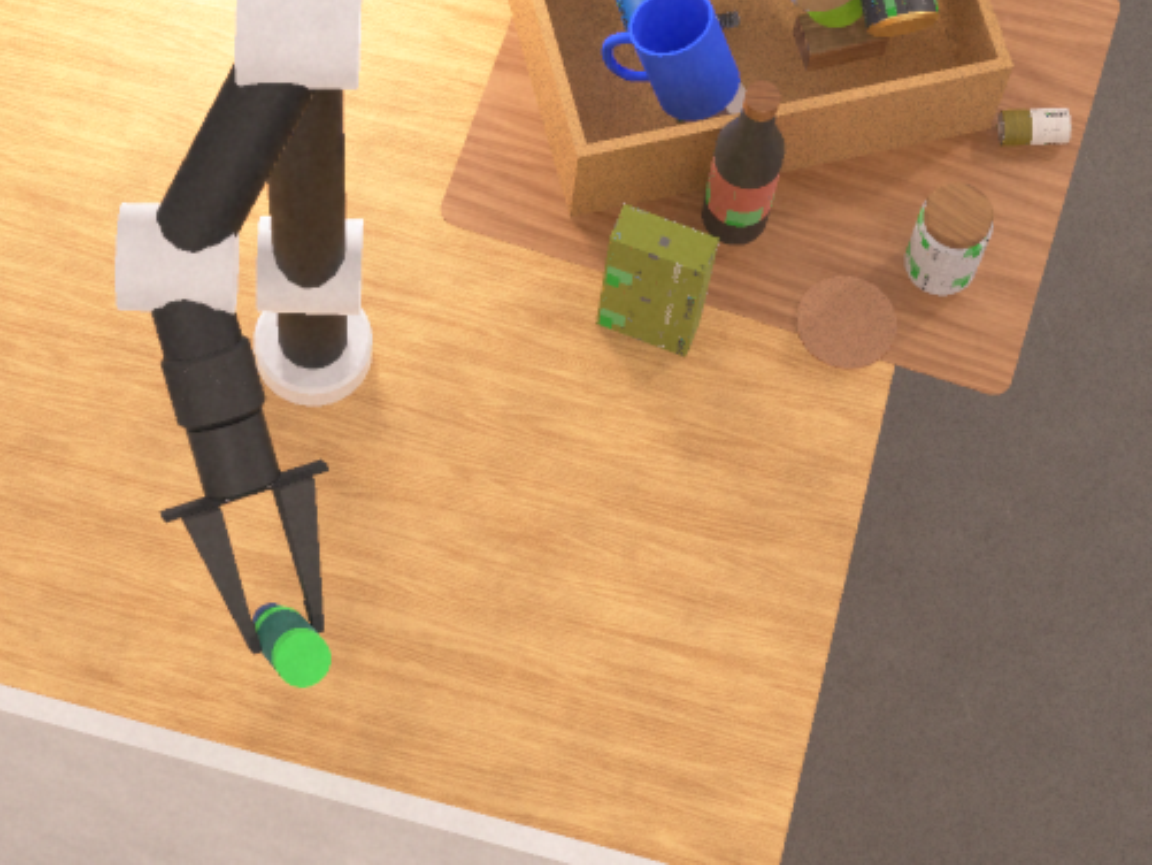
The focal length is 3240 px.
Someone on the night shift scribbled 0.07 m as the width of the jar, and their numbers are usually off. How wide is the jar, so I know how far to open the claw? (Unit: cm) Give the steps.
Distance ≈ 283.7 cm
Edges: (915, 224), (983, 252)
Apparent span = √((983 - 915)² + (252 - 224)²) = 74 px
Actual span = distance · apparent span / focal length = 283.7 · 74 / 3240 = 6.5 cm
